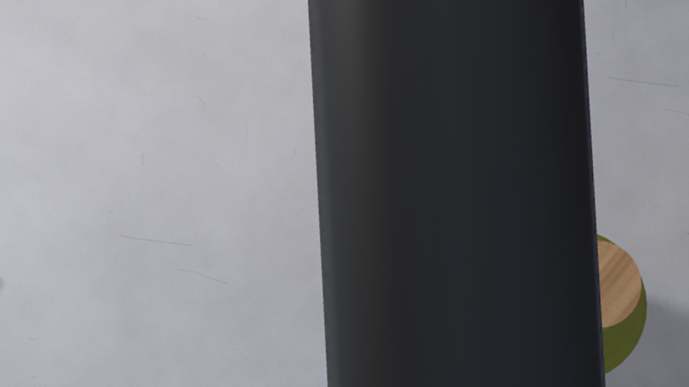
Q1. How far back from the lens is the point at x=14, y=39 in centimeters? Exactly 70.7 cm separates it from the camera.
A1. 70.7 cm

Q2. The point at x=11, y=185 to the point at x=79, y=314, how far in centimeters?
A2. about 5.2 cm

